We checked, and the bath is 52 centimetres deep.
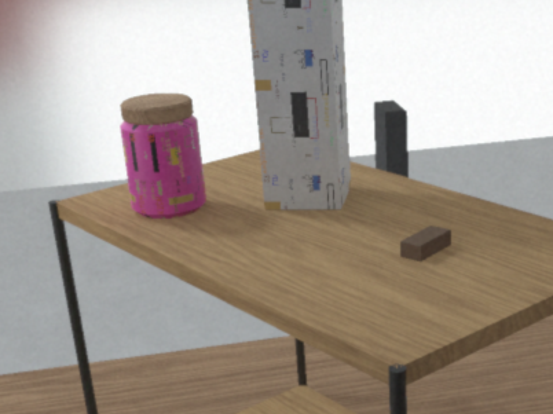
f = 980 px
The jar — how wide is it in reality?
Approximately 6.5 centimetres.
